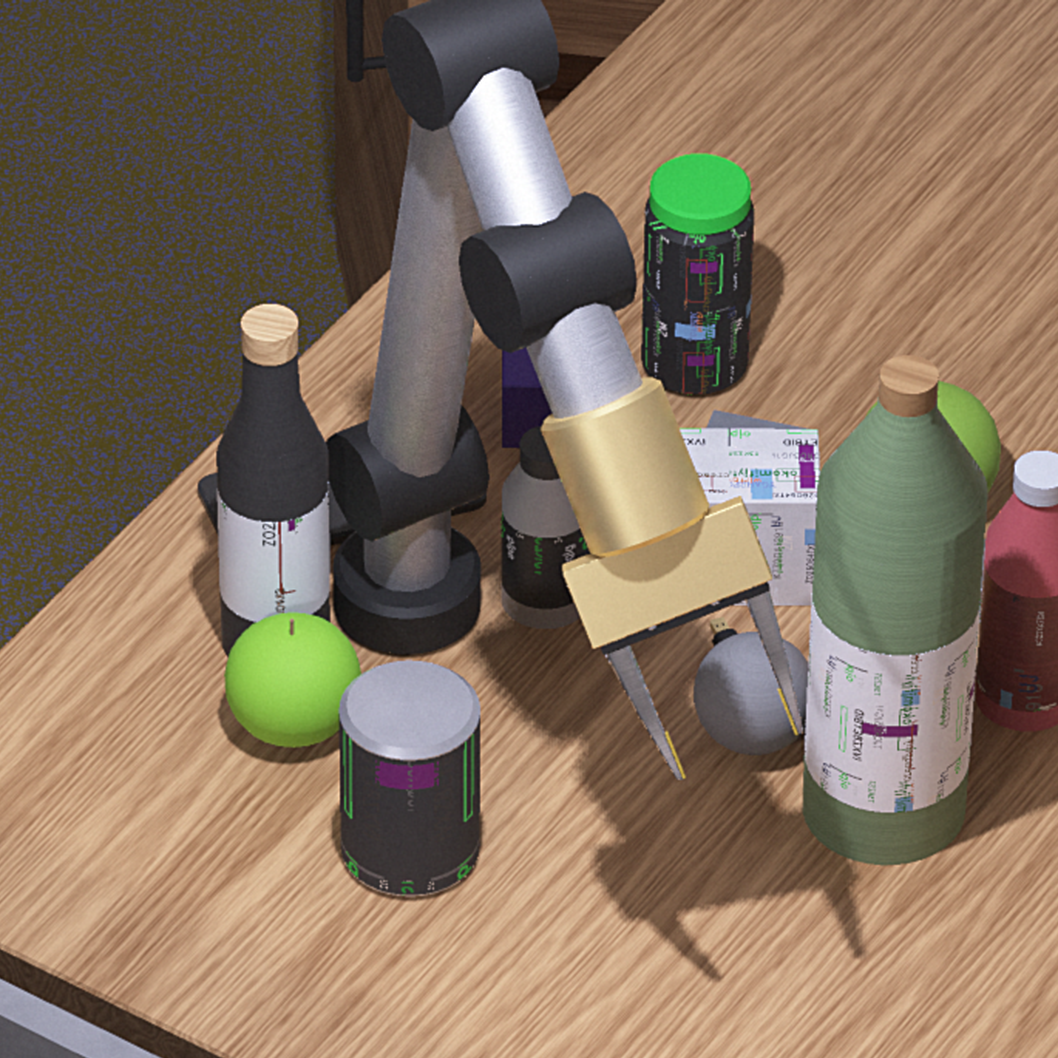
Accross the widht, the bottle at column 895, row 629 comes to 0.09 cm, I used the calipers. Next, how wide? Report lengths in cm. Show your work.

0.09 cm can't be right, so I'll go by the picture.
Depth ≈ 380.3 cm
Endpoints: (812, 605), (978, 615)
Size in pixels = √((978 − 812)² + (615 − 605)²) = 166 px
Focal length ≈ 7310 px
True size = depth × size in pixels ÷ focal length = 380.3 × 166 ÷ 7310 = 8.6 cm
